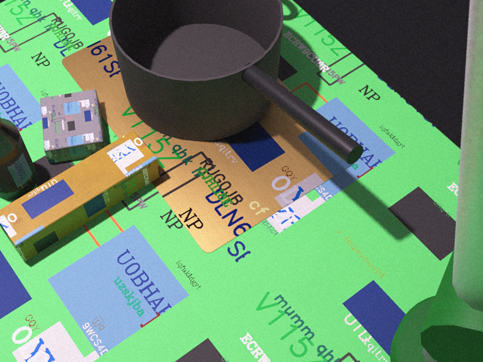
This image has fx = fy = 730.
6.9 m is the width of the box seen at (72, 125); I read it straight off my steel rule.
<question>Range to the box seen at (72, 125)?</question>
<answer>approx. 86.2 cm</answer>
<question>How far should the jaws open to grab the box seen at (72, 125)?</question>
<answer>It looks closer to 6.9 cm, so I'd double-check that 6.9 m.</answer>
